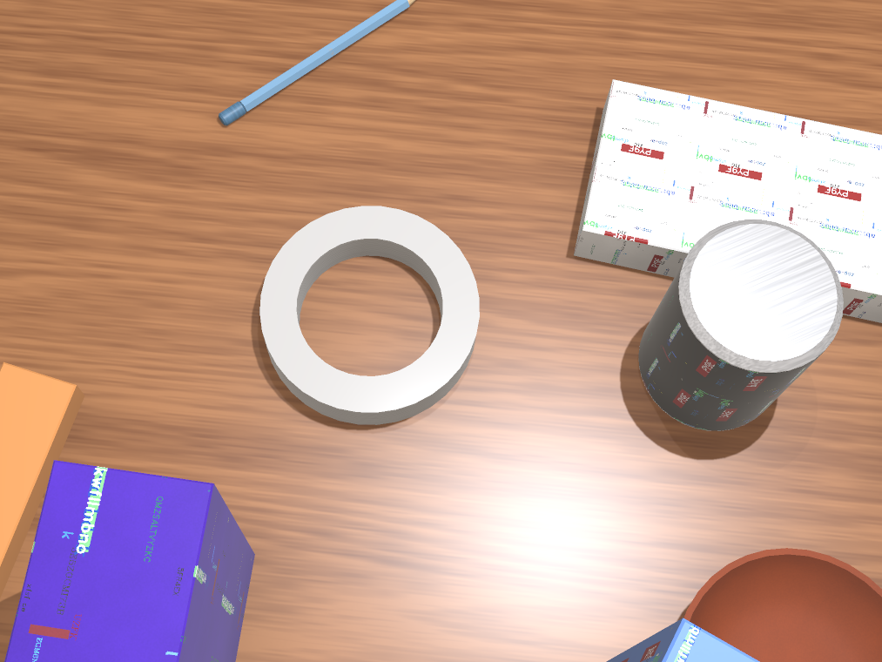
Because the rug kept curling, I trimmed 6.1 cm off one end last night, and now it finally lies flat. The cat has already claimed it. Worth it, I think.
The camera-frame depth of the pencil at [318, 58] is 74.6 cm.
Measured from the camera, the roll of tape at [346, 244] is 68.8 cm away.
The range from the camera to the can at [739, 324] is 57.7 cm.
